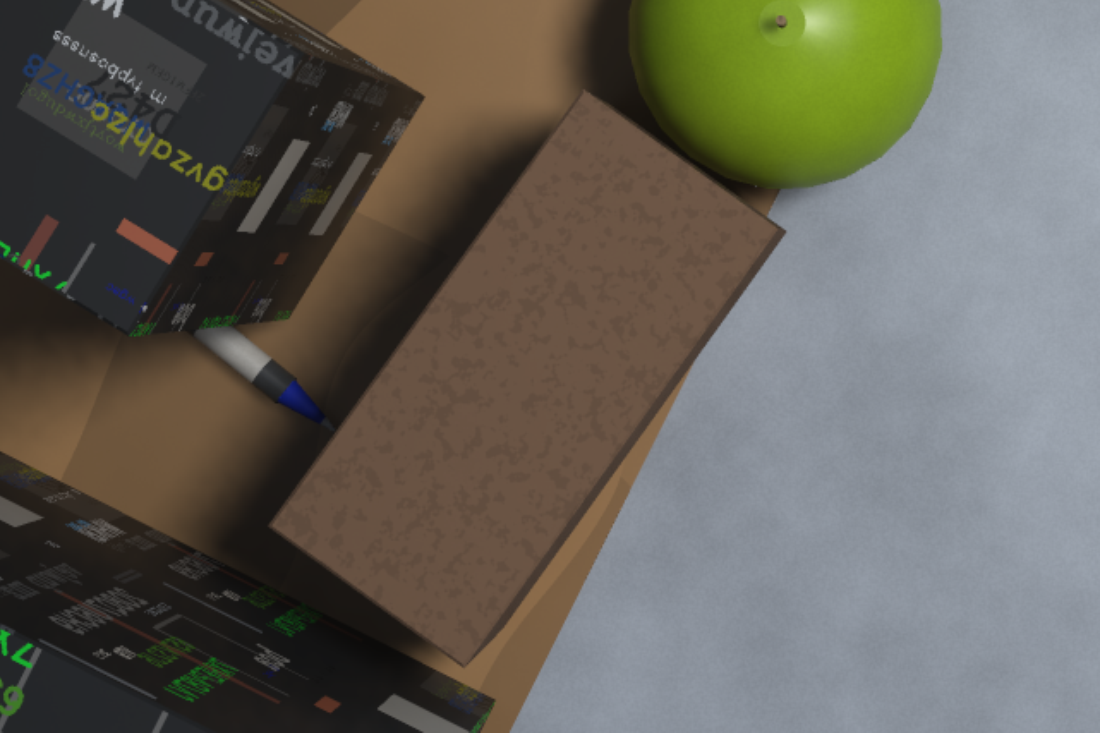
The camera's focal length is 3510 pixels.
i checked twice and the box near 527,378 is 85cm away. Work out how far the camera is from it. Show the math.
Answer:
Distance = 85.0 cm (as stated)
There's nothing to calculate: the depth is 85.0 cm.
